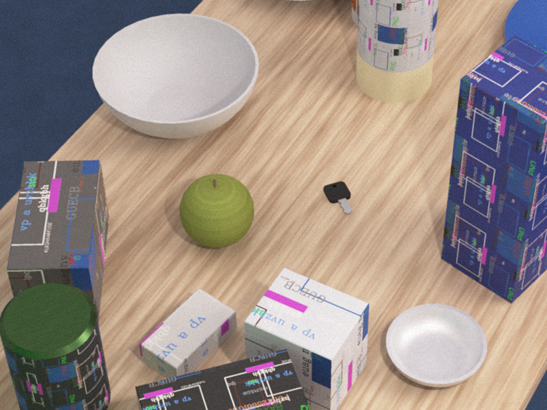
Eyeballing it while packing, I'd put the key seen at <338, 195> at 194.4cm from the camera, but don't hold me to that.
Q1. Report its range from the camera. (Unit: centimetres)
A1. approx. 126cm

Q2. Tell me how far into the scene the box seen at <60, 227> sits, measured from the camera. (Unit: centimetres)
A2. approx. 114.4cm

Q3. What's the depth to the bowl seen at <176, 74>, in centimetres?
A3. approx. 137.5cm

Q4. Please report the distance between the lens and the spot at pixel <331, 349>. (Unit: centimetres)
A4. approx. 104.2cm

